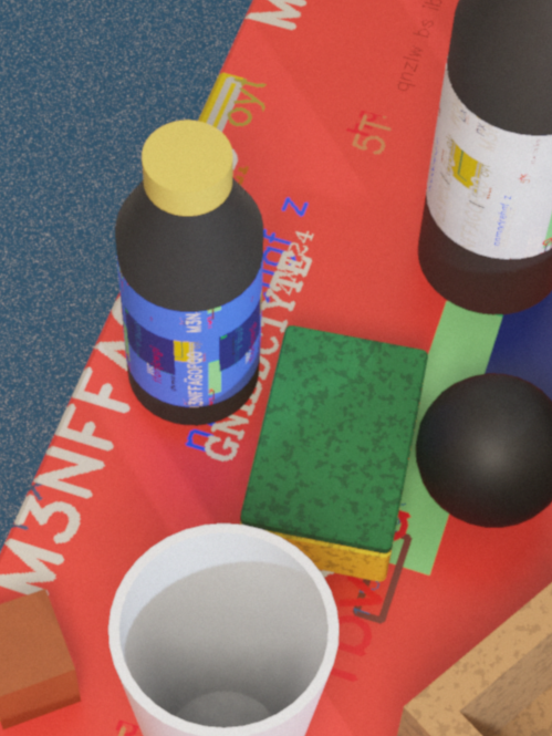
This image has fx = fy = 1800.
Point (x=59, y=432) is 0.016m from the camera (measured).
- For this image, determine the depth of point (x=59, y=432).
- Roughly 0.694m. The 0.016m figure must have the wrong number or unit.
